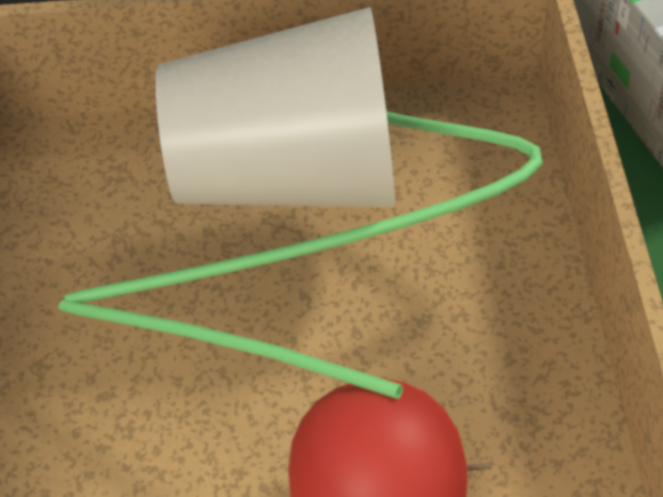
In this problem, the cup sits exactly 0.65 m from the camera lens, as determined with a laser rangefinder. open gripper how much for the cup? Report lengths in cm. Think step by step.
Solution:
Distance = 65.0 cm (given)
Edge pixels: (160, 134), (385, 106)
Size in the image = √((385 - 160)² + (134 - 106)²) = 227 px
Focal length ≈ 1500 px
Actual size = distance · size in the image / focal length = 65.0 · 227 / 1500 = 9.8 cm
